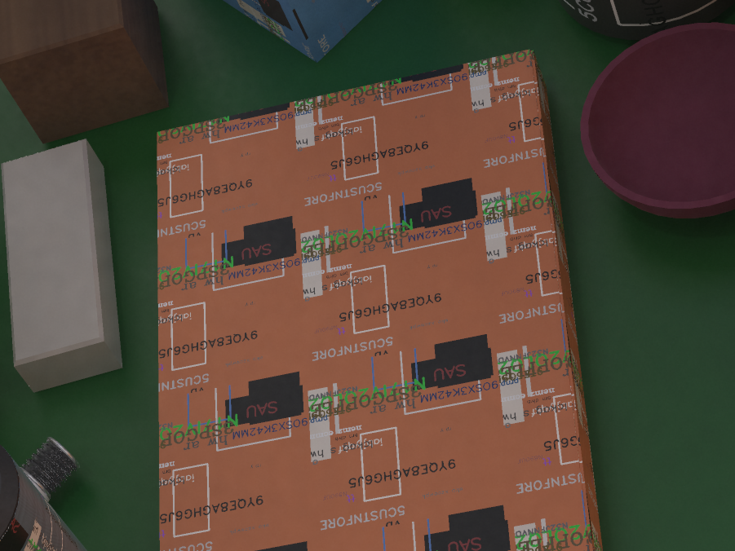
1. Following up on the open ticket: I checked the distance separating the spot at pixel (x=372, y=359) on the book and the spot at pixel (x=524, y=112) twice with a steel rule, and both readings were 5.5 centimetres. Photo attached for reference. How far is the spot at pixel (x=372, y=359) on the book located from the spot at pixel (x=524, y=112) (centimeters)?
5.5 centimetres
